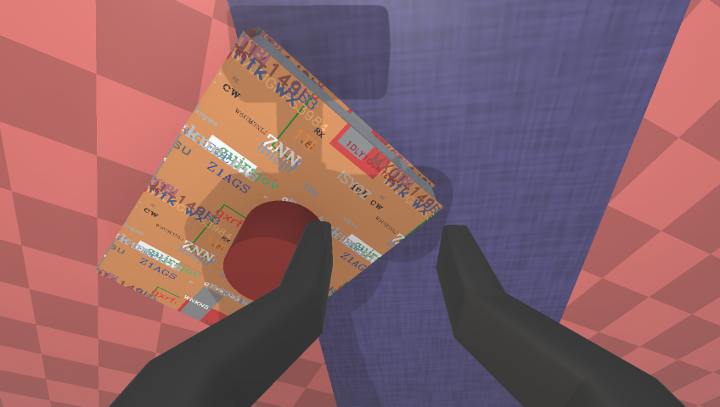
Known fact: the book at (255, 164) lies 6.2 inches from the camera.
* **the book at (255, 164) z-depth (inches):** 6.2
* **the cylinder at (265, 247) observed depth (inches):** 5.7
